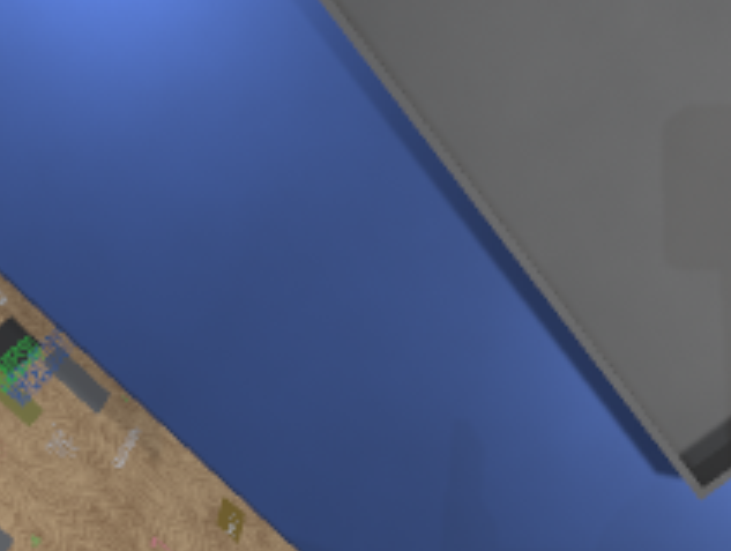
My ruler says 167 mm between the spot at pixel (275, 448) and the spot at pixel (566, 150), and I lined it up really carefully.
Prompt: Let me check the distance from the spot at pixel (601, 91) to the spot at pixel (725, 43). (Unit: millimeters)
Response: 51 mm

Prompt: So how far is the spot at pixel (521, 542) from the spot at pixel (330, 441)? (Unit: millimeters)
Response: 91 mm

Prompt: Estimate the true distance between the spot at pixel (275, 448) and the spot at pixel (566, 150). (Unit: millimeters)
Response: 167 mm

